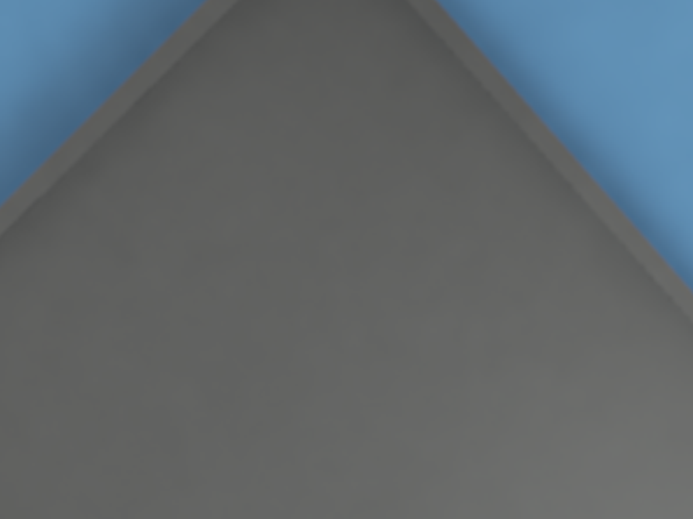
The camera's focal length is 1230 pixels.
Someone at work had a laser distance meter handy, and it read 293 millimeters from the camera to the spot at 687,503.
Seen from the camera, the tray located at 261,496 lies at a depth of 292 millimeters.
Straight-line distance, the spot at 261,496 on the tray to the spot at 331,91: 97 millimeters.
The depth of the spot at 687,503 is 293 millimeters.
